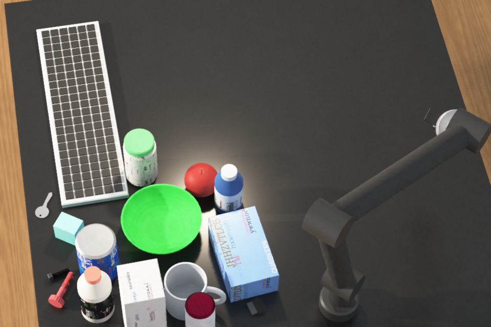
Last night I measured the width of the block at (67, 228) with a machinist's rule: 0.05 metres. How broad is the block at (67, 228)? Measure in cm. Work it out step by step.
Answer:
Physical span = 5.0 cm (given)
Answer: 5.0 cm
